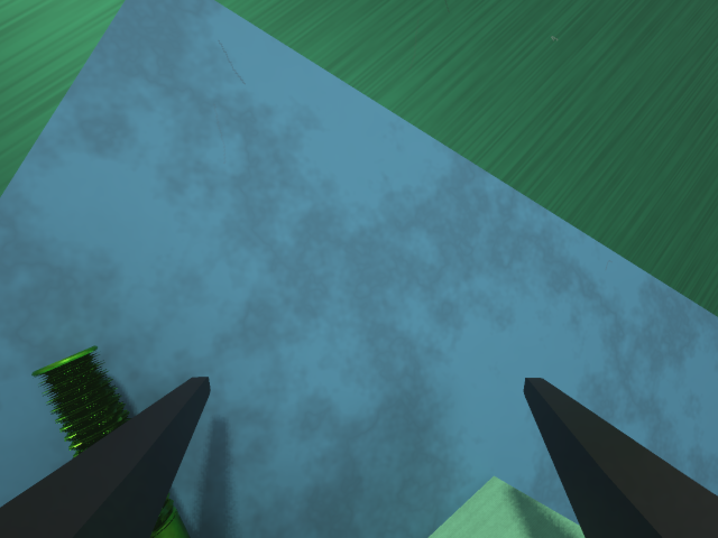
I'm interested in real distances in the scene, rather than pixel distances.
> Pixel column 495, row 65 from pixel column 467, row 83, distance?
Approximately 1.4 centimetres.
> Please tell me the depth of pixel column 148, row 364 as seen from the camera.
It's roughly 9.8 centimetres from the lens.
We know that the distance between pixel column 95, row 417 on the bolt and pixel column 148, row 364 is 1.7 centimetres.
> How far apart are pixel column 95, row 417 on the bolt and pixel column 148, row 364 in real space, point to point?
1.7 centimetres, going by the figure you gave.
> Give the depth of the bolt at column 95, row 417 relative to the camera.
That's 8.4 centimetres.
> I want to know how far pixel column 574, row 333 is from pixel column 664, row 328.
I get 4.4 centimetres.
